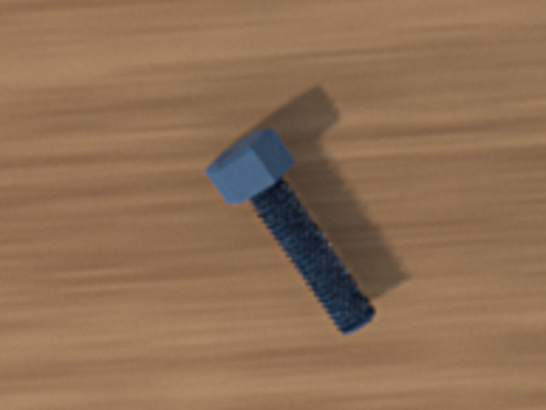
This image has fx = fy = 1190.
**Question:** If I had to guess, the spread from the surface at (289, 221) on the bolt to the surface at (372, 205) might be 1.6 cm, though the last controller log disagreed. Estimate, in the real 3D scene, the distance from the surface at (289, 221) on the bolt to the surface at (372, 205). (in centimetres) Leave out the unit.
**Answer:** 2.1

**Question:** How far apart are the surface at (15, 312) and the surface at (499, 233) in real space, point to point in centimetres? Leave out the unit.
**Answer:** 11.4

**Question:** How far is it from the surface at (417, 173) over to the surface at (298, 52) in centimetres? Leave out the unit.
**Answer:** 3.8

